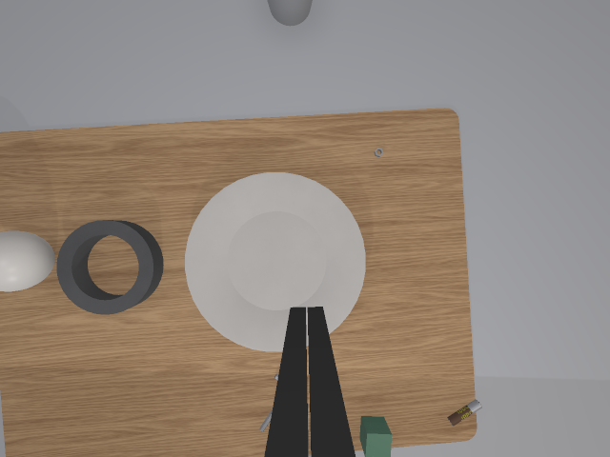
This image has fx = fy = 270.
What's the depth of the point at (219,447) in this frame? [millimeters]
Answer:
345mm
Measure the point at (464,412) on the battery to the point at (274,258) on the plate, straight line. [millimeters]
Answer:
310mm
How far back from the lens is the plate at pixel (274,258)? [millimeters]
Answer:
341mm
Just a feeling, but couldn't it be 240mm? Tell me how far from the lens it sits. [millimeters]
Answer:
341mm
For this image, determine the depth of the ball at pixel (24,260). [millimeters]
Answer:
286mm
